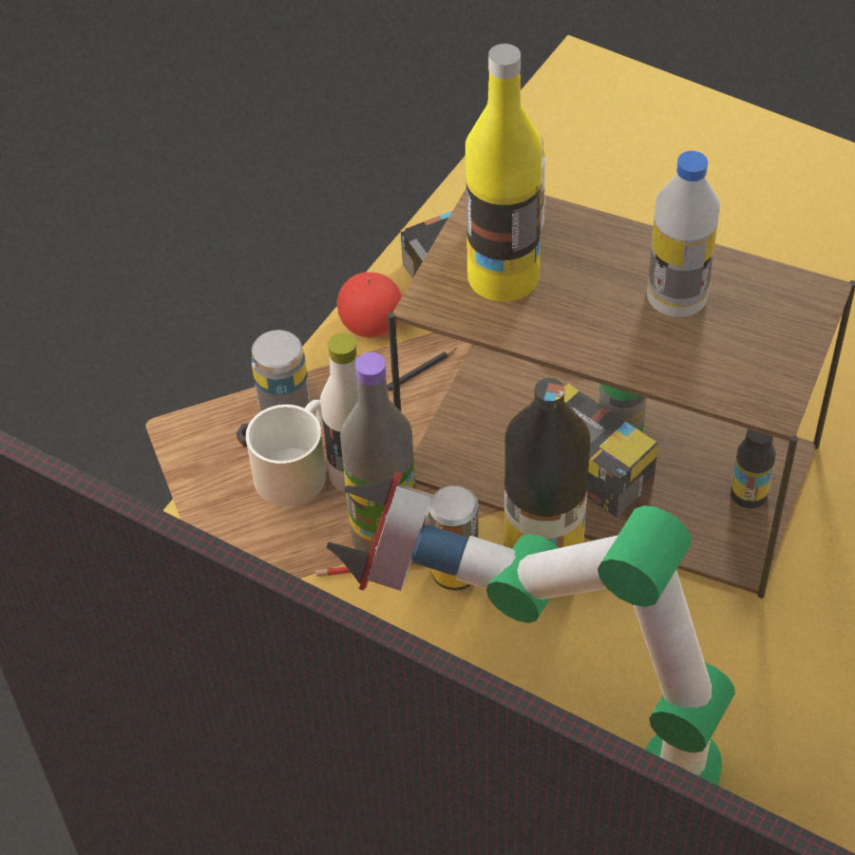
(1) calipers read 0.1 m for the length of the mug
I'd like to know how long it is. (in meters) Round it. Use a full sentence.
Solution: Along its longest axis, the mug measures 0.1 m.
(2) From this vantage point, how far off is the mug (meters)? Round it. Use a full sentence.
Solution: Measured from the camera, the mug is 1.8 m away.
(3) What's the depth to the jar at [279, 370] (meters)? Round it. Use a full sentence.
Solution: Along the camera's viewing axis, the jar at [279, 370] is 1.8 m out.
